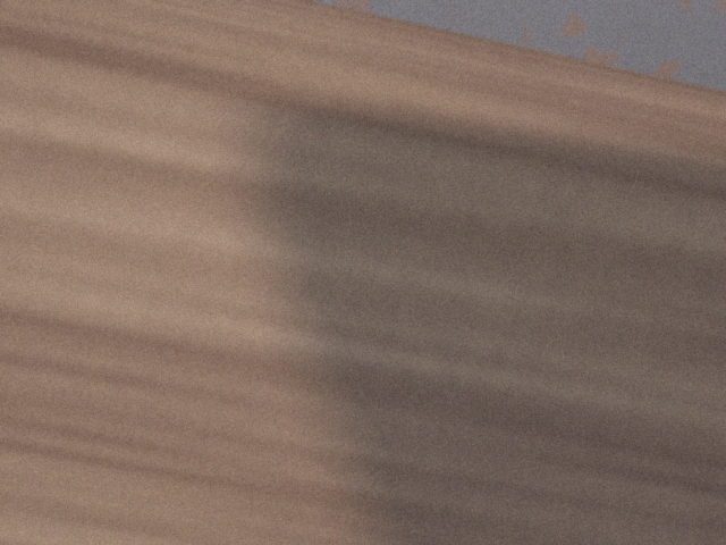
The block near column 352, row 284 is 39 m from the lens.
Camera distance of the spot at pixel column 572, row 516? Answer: 48 millimetres
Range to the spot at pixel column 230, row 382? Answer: 43 millimetres
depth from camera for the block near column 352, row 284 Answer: That 39 m doesn't fit this picture. I'd estimate 39 millimetres.
